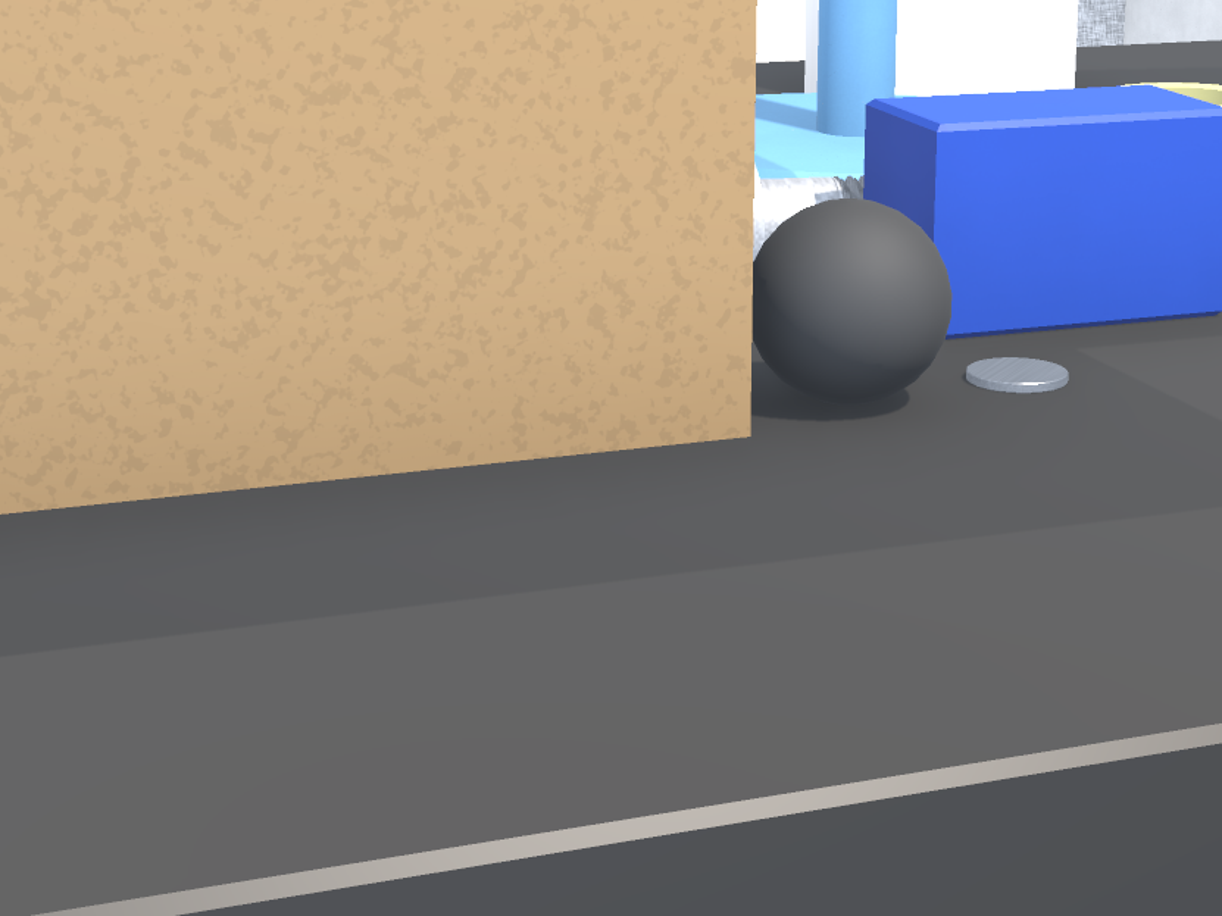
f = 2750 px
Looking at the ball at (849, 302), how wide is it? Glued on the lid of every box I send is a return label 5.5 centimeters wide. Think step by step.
Distance ≈ 51.9 cm
Edge pixels: (753, 302), (950, 302)
Apparent size = 950 - 753 = 197 px
Real size = distance × apparent size / focal length = 51.9 × 197 / 2750 = 3.7 cm
